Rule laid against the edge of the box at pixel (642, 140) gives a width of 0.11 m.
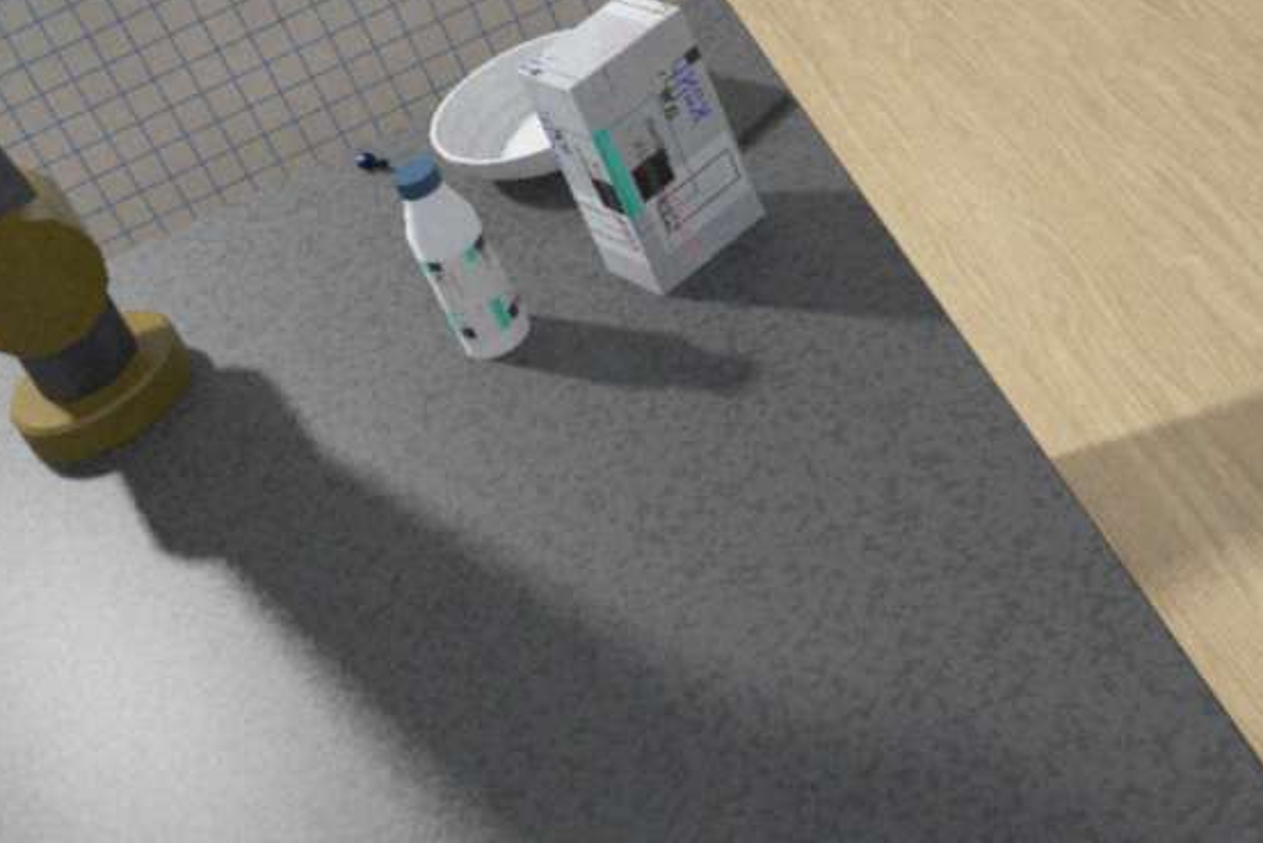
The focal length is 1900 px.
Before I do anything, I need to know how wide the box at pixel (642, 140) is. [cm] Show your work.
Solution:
True size = 11.0 cm (given)
So the width is 11.0 cm.
